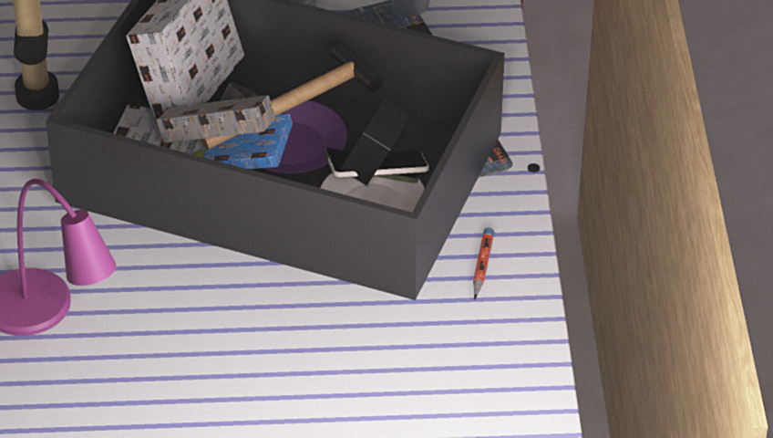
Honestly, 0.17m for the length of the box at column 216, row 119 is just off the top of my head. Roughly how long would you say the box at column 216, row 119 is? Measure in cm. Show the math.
Depth ≈ 386.9 cm
Endpoints: (158, 125), (273, 112)
Apparent size = √((273 − 158)² + (125 − 112)²) = 116 px
Focal length ≈ 2550 px
True size = depth × apparent size / focal length = 386.9 × 116 / 2550 = 17.6 cm
